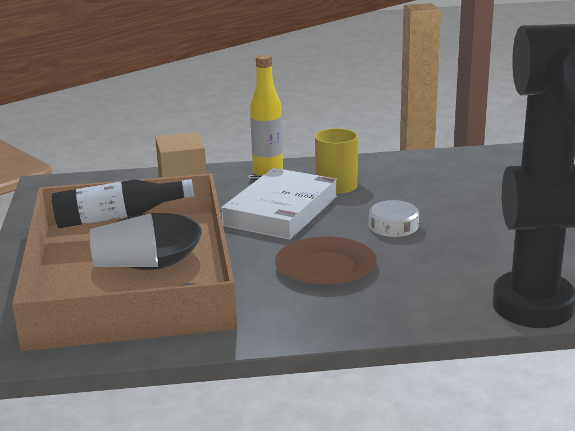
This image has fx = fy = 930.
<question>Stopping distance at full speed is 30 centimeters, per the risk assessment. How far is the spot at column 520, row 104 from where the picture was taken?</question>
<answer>429 centimeters</answer>
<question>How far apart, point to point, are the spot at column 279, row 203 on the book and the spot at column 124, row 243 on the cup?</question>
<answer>35 centimeters</answer>
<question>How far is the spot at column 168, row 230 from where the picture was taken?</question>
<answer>156 centimeters</answer>
